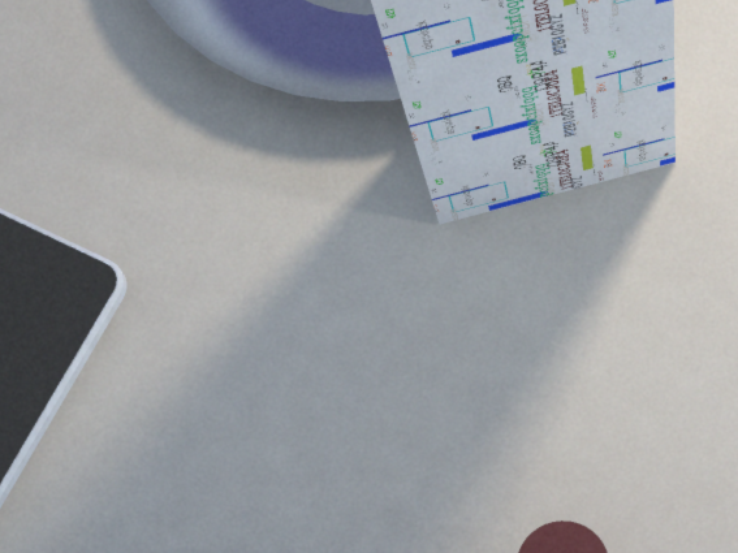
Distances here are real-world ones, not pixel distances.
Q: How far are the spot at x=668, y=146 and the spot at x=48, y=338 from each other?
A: 23.5 cm
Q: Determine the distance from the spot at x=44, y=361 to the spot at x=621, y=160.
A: 22.1 cm
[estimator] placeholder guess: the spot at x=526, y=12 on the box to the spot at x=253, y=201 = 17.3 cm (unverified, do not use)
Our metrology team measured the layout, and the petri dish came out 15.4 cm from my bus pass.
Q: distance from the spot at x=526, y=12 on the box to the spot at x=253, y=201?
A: 18.6 cm
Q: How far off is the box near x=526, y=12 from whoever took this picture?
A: 63.4 cm
